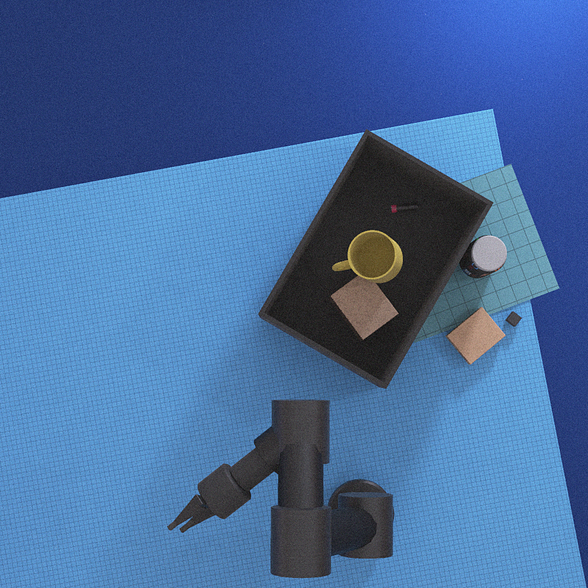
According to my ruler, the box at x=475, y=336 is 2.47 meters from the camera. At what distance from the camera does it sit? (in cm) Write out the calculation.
Depth = 247.0 cm (as stated)
Answer: 247.0 cm
